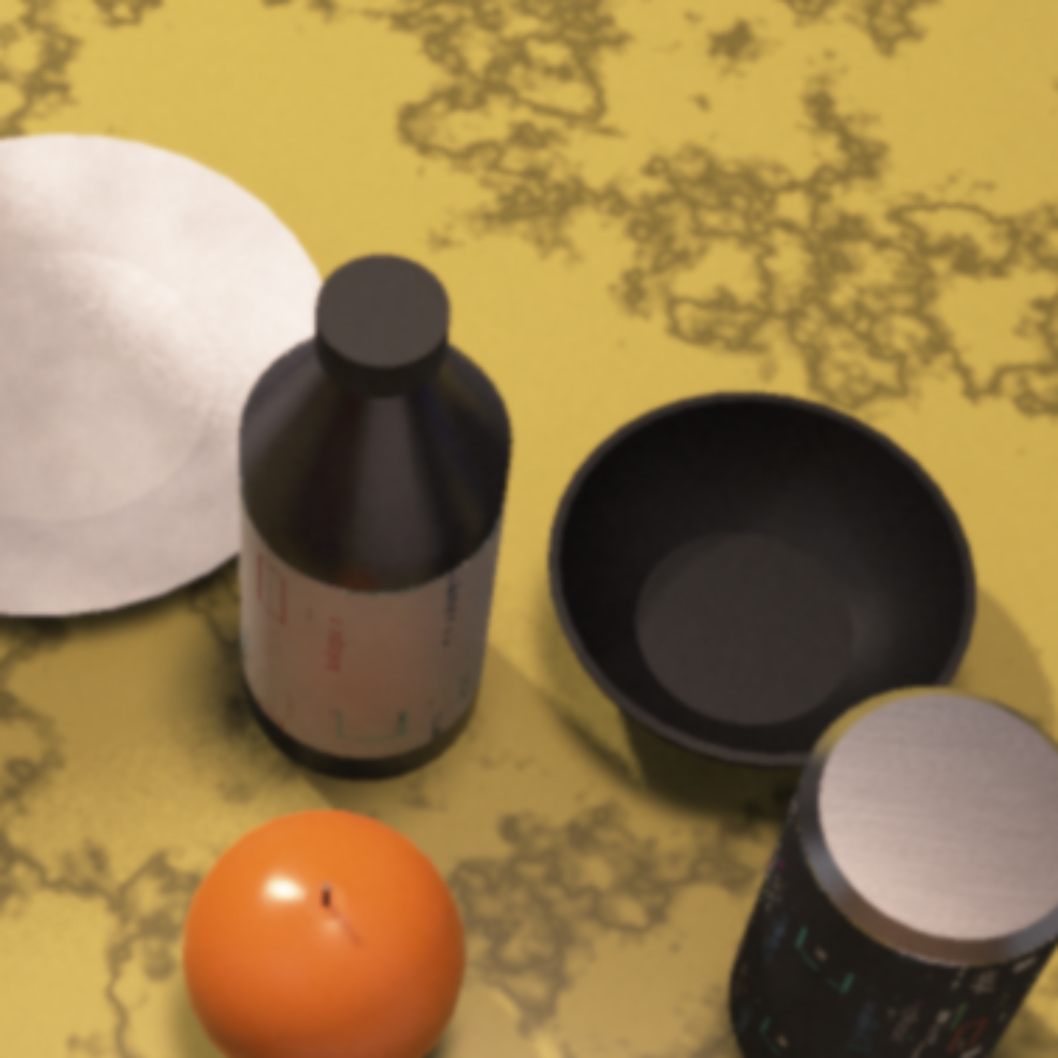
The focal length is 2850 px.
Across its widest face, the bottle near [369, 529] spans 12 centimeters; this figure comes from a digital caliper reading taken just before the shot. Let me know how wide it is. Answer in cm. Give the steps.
Physical size = 12.0 cm (as stated)
Answer: 12.0 cm
